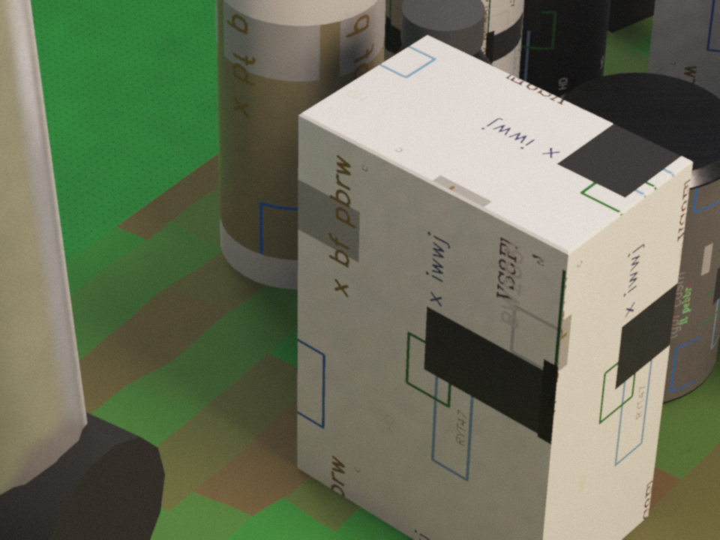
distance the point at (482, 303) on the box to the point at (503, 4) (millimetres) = 213
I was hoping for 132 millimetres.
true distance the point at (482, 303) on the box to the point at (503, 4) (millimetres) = 213
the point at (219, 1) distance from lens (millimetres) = 928
